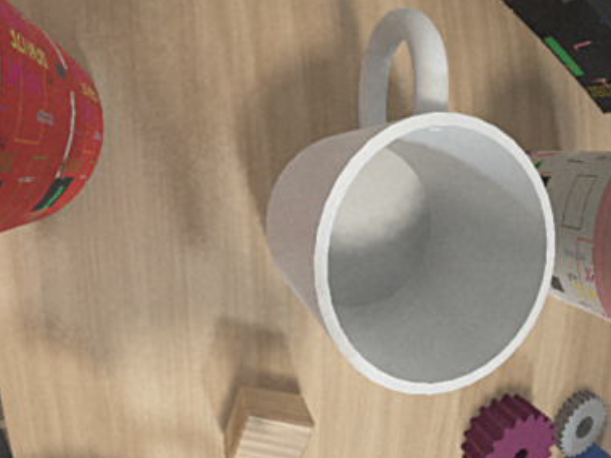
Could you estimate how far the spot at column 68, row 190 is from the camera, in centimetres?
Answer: approximately 14.7 cm
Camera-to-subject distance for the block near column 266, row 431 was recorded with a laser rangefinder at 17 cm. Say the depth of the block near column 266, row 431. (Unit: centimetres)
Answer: 17 cm
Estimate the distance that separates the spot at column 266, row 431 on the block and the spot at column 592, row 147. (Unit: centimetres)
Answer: approximately 20.5 cm
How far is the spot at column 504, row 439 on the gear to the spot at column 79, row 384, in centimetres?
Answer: approximately 19.1 cm
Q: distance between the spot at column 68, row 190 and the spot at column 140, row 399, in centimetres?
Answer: approximately 9.4 cm
